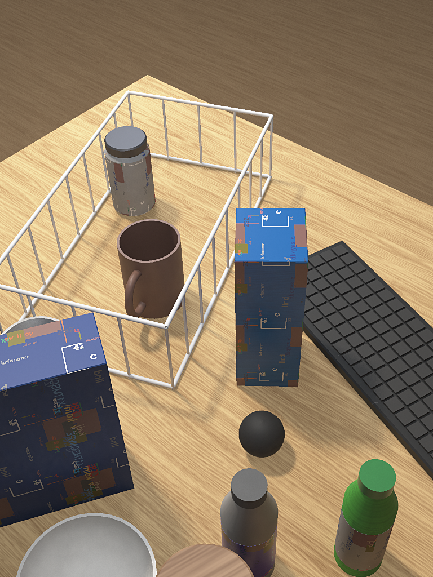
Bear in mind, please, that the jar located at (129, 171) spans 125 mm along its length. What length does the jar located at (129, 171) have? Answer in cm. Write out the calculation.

Physical size = 12.5 cm (given)
There's nothing to calculate: the length is 12.5 cm.
